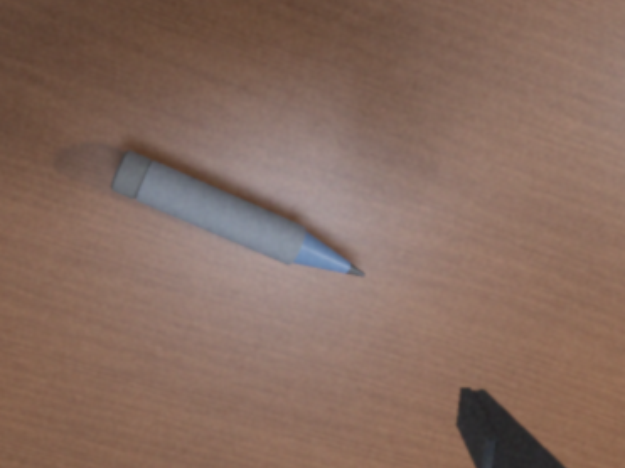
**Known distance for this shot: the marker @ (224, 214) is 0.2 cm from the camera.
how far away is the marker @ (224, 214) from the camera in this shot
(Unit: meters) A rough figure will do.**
0.2 cm can't be right. It looks like about 0.2 m.

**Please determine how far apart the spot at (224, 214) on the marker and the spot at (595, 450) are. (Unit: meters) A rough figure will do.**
0.19 m.

